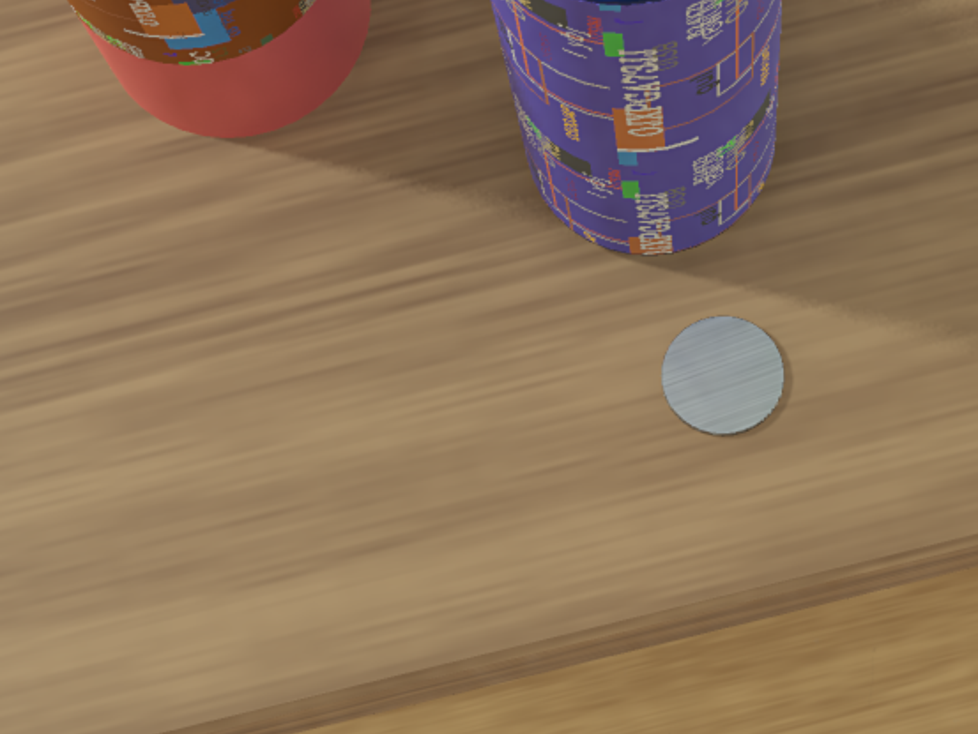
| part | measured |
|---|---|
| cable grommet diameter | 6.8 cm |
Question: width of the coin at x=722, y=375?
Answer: 2.5 cm.

